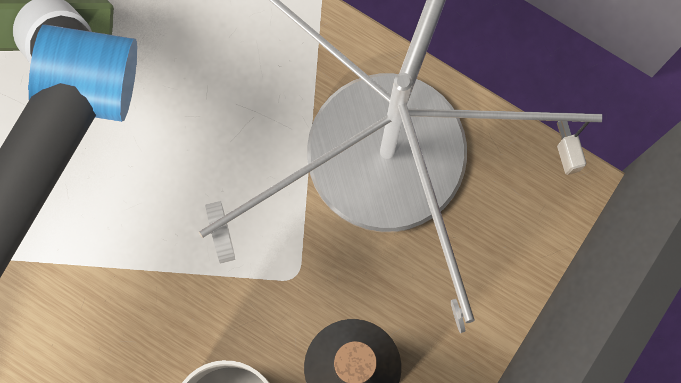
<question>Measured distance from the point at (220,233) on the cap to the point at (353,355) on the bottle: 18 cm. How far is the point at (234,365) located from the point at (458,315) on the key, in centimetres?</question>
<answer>31 cm</answer>
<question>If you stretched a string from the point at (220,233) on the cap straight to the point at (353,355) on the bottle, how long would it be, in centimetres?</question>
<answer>18 cm</answer>
